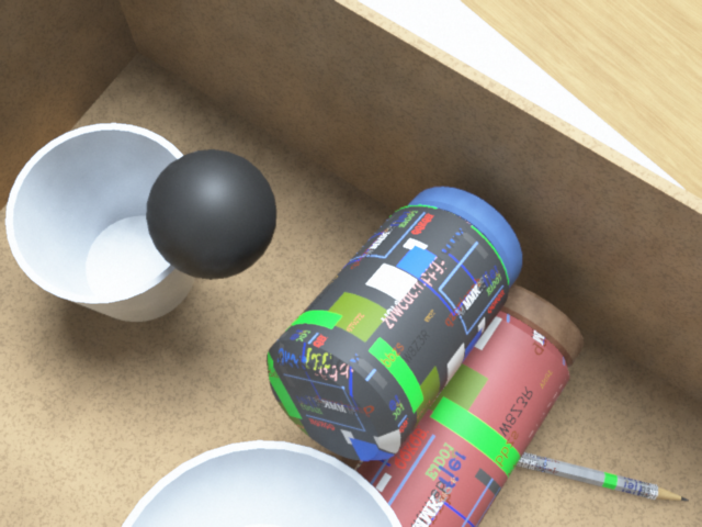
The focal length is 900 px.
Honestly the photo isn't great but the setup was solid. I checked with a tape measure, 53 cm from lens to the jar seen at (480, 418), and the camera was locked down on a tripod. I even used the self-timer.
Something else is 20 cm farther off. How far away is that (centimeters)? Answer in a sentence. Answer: Going by the figure you gave, it's 73 cm.
